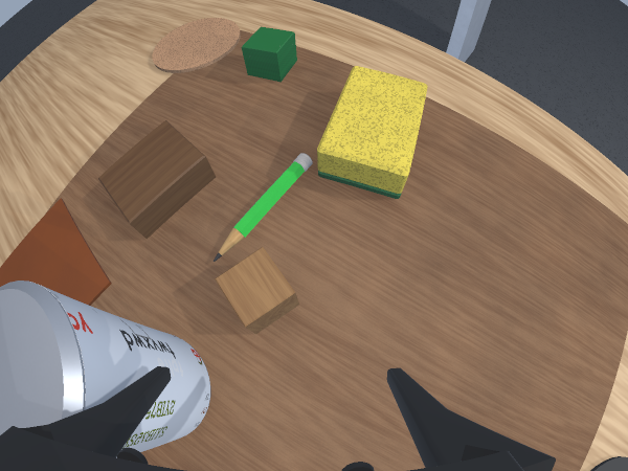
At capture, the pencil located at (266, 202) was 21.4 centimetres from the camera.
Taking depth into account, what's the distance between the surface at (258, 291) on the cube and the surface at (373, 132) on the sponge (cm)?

12 cm

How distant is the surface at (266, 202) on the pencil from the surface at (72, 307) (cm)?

14.1 cm

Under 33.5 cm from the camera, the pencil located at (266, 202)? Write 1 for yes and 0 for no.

1

